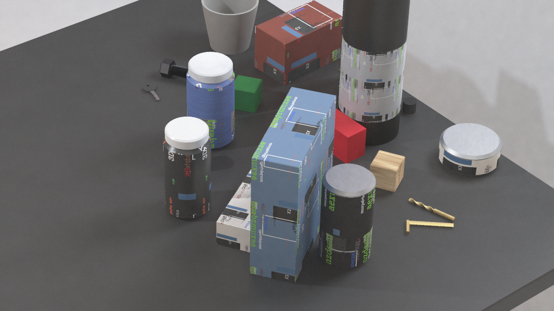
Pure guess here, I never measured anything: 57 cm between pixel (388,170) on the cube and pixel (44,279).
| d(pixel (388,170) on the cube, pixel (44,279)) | 48 cm. |
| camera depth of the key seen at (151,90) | 218 cm. |
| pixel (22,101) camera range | 216 cm. |
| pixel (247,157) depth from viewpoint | 206 cm. |
